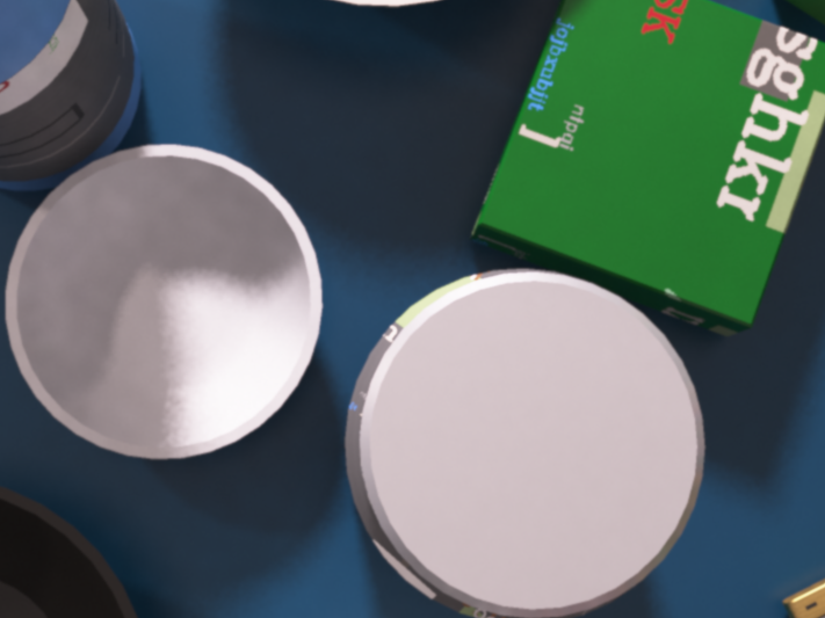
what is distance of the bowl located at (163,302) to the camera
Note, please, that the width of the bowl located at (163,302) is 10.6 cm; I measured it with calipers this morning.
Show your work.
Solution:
Actual size: about 10.6 cm (your figure)
Edge pixels: (6, 302), (320, 302)
Size in the image = 320 - 6 = 314 px
Focal length: about 1550 px
Distance = focal length * actual size / size in the image = 1550 * 10.6 / 314 = 52.3 cm
